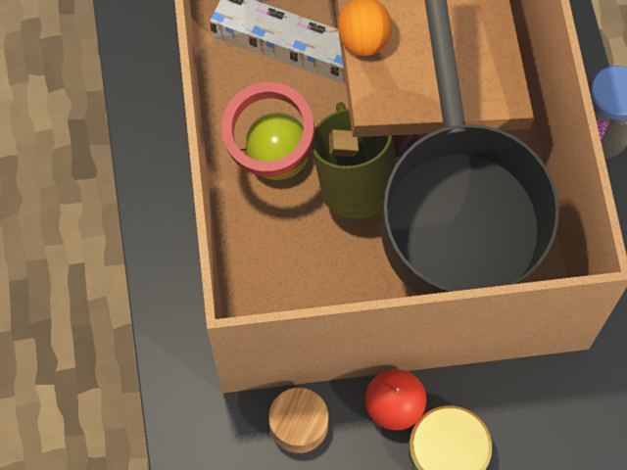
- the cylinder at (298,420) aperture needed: 6 cm
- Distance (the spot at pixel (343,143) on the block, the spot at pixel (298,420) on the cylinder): 30 cm
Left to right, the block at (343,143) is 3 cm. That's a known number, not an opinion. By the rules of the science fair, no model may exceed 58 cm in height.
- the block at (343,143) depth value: 146 cm
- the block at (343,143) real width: 3 cm
